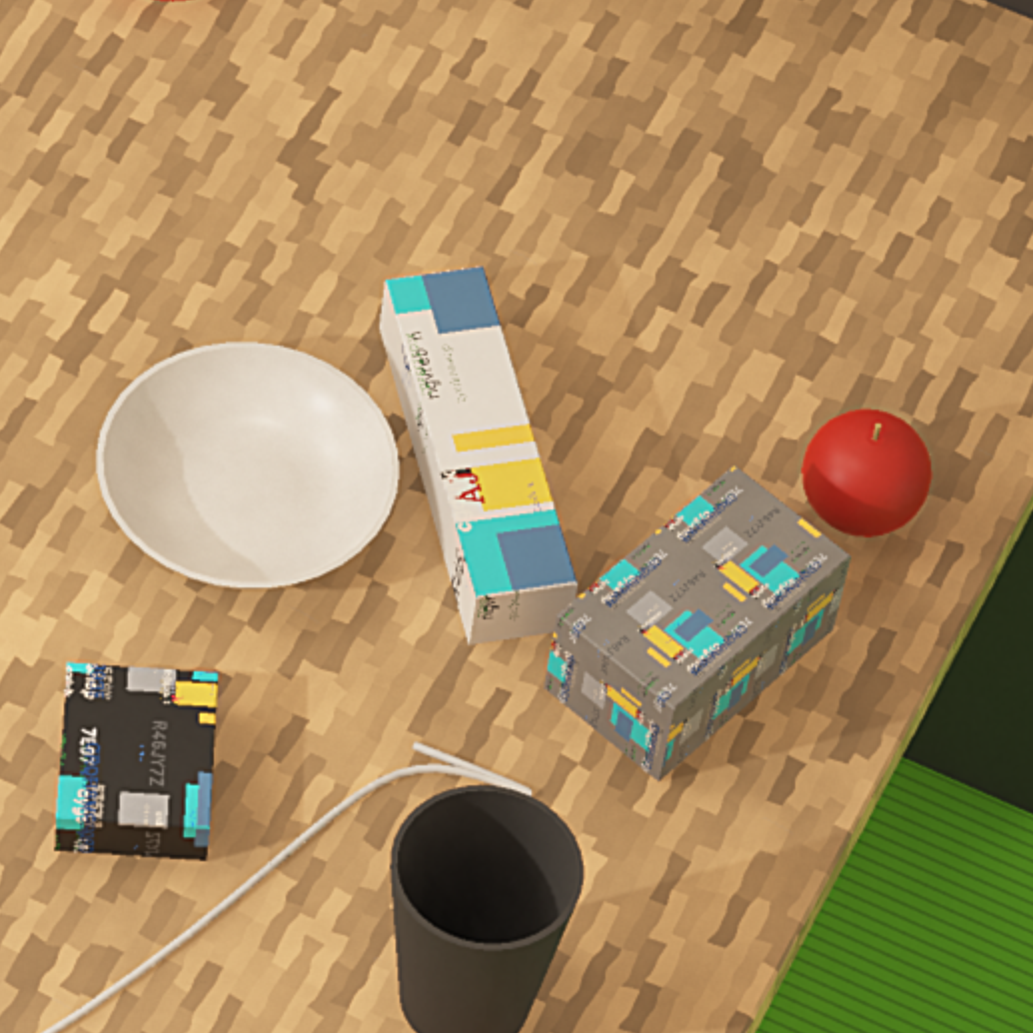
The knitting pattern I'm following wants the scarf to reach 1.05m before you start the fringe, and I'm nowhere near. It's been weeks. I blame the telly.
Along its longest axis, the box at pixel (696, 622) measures 0.14m.
